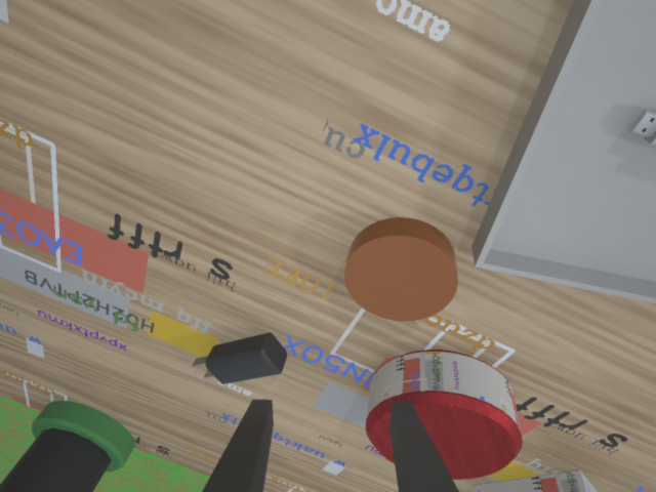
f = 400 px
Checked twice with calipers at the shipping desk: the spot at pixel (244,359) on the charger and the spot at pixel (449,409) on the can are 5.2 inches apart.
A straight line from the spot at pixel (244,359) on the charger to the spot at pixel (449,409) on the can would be 5.2 inches long.
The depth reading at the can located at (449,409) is 8.9 inches.
